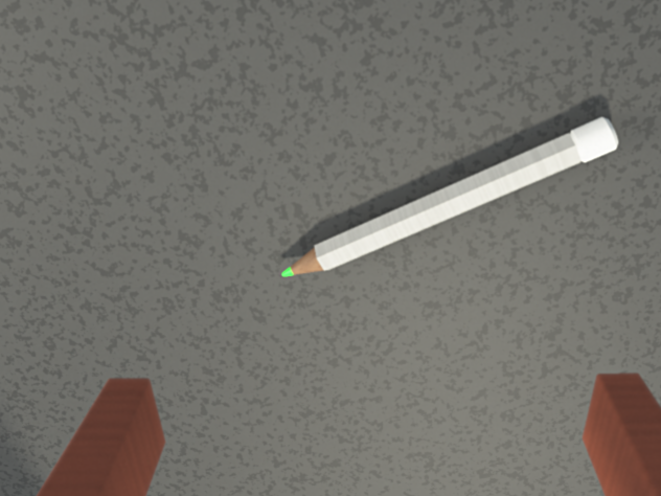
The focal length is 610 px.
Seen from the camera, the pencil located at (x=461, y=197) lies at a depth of 16.6 cm.
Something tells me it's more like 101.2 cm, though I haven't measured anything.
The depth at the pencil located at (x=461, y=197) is 16.6 cm.
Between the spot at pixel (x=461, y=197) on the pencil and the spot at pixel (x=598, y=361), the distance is 8 cm.
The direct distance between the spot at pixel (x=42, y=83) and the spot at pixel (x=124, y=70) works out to 2.4 cm.
